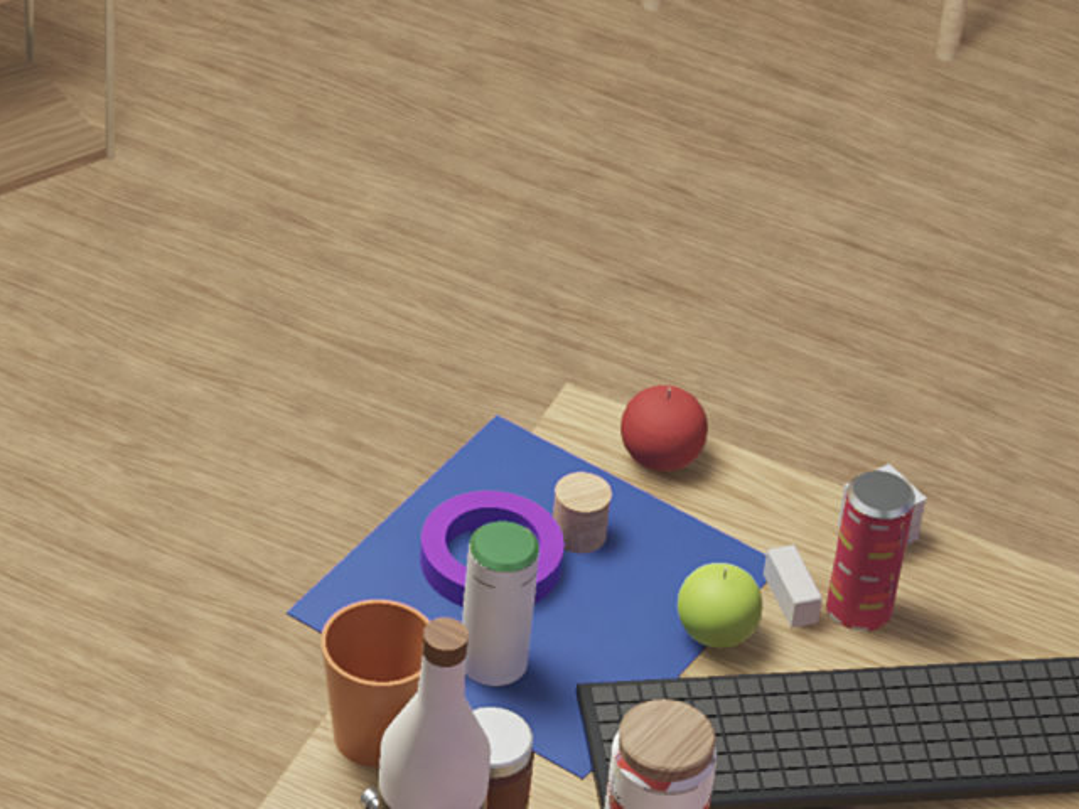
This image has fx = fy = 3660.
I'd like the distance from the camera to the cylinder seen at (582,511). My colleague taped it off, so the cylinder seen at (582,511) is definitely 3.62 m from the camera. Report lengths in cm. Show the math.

Depth ≈ 362.0 cm (your figure)
There's nothing to calculate: the depth is 362.0 cm.
